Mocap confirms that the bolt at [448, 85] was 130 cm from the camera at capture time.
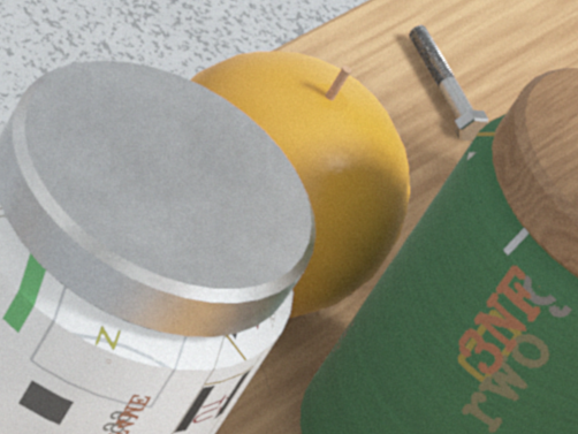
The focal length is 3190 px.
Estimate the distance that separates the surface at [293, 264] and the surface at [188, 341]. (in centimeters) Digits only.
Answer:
3.9
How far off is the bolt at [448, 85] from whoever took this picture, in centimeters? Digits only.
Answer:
130
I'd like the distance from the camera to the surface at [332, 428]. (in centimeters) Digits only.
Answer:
109.2
